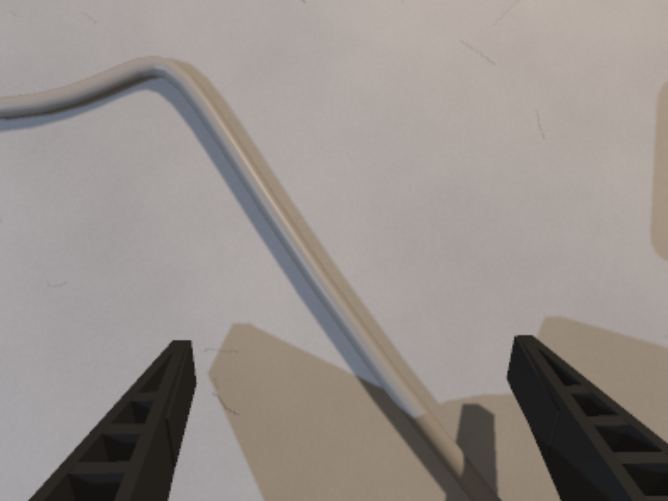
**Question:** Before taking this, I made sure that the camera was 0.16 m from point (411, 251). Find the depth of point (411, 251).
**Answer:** 0.16 m

